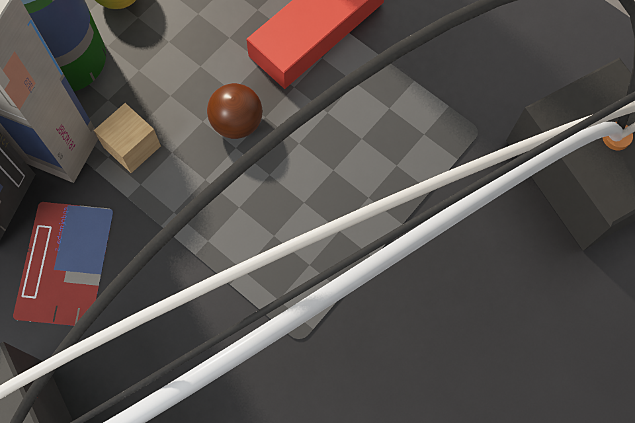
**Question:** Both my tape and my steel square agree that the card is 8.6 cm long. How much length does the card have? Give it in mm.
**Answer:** 86 millimeters.

